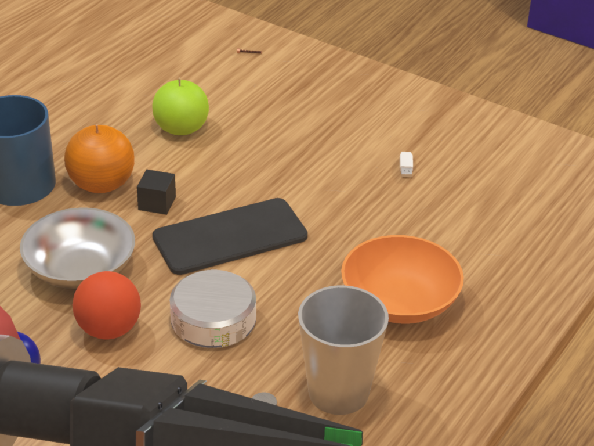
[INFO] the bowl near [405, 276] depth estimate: 1.39 m
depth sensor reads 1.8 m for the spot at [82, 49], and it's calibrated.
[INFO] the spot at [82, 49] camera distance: 1.8 m
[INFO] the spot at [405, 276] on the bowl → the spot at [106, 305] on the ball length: 0.33 m
